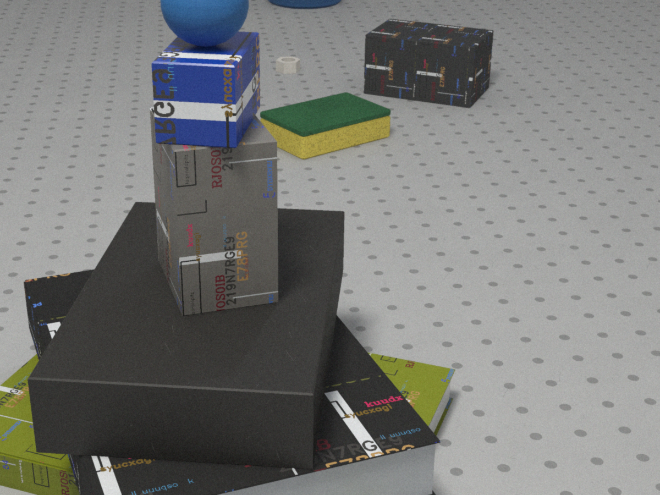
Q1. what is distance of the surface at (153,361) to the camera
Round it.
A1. Roughly 53 cm from the viewpoint.

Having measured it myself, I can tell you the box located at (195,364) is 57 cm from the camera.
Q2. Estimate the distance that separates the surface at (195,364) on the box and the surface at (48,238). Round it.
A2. 43 cm

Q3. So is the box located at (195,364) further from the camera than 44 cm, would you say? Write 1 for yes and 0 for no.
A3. 1

